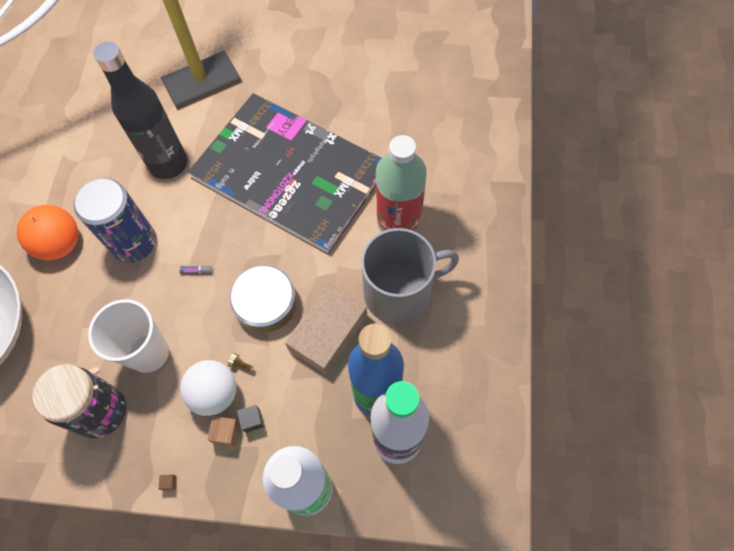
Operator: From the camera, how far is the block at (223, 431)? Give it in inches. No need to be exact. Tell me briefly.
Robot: Around 30 in.
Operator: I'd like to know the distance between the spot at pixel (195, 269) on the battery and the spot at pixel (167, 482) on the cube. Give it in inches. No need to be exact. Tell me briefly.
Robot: Roughly 11 in in a straight line.
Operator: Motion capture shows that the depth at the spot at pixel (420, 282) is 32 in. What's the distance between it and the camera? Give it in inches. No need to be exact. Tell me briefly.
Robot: According to the information above, 32 in.
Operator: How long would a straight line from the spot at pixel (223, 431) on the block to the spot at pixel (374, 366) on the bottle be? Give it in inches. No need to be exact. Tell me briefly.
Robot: Straight line: 9 in.
